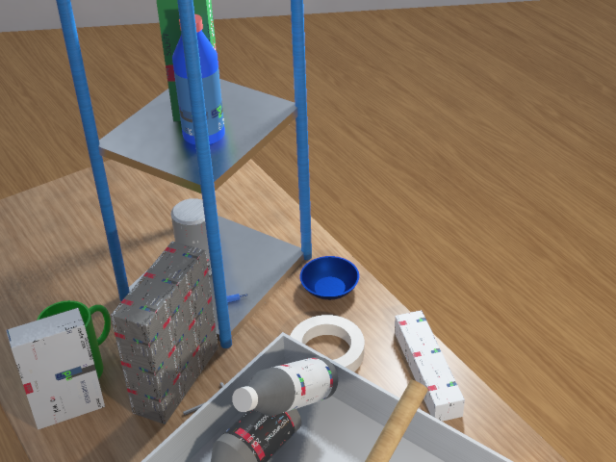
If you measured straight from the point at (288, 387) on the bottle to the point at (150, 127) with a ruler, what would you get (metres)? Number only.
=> 0.45
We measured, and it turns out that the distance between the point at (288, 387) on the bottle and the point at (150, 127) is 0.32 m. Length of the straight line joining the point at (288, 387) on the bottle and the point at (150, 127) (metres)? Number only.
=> 0.32
